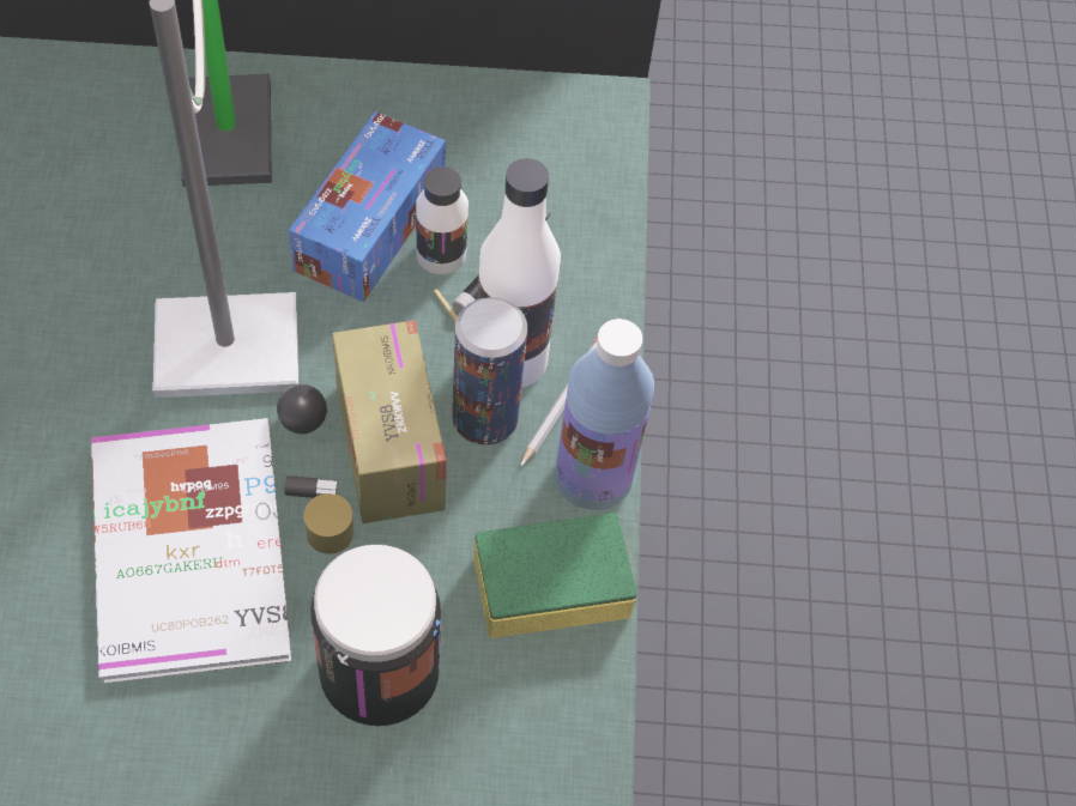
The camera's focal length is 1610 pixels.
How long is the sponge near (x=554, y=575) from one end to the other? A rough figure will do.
Approx. 11 cm.
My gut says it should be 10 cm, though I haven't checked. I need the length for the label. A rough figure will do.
Approx. 11 cm.
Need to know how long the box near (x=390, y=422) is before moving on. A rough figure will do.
Approx. 15 cm.
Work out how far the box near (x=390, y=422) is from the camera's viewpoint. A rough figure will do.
Approx. 120 cm.
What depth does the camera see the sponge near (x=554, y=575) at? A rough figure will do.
Approx. 118 cm.
